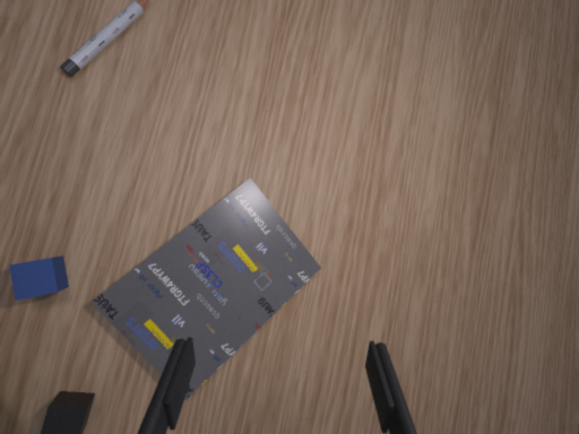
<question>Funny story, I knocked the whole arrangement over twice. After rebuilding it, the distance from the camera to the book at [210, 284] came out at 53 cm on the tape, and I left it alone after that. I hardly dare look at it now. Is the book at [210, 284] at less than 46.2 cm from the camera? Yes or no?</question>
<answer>No</answer>
